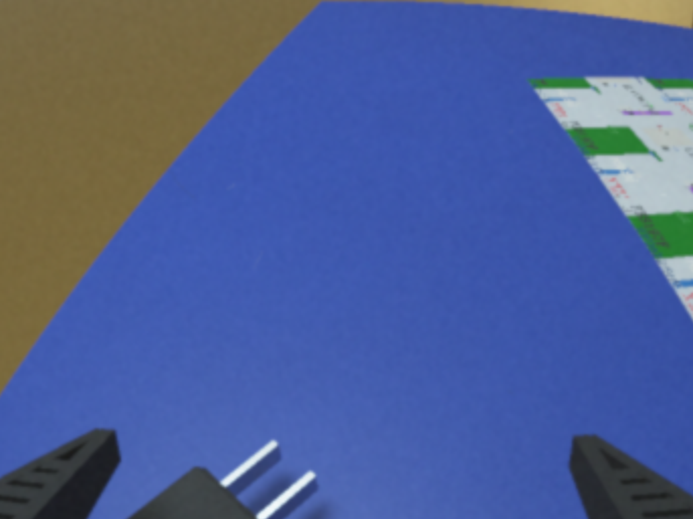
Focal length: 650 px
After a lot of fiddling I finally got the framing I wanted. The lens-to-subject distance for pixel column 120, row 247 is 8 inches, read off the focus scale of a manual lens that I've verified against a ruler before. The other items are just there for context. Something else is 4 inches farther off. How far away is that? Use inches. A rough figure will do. 12
